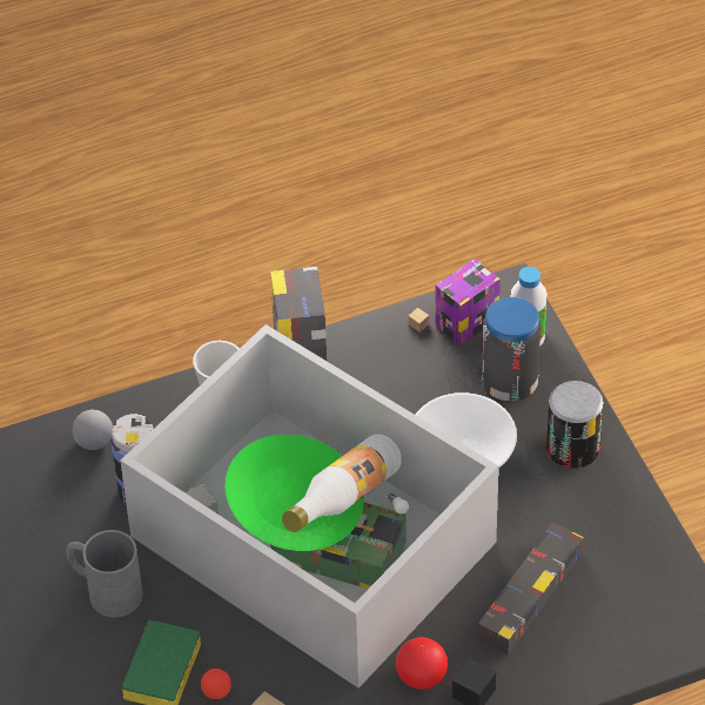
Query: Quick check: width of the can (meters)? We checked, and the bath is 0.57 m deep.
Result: Close to 0.07 m.
